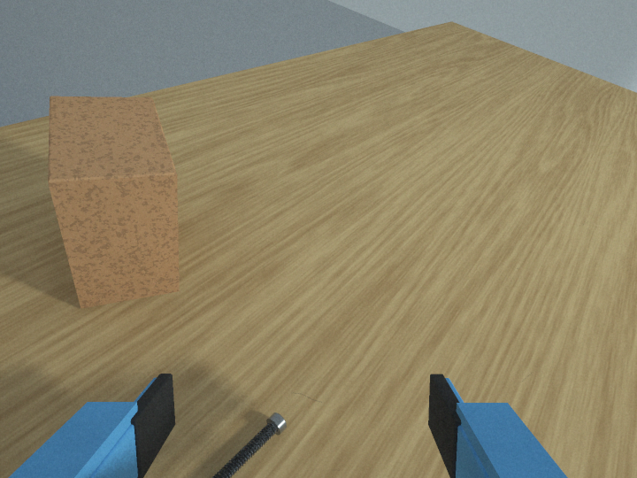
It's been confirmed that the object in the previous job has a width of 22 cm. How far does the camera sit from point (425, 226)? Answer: Approximately 35.7 cm.
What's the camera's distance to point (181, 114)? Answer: Approximately 41.2 cm.
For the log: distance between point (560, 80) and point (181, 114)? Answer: Approximately 73.9 cm.
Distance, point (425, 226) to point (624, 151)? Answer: Approximately 42.4 cm.
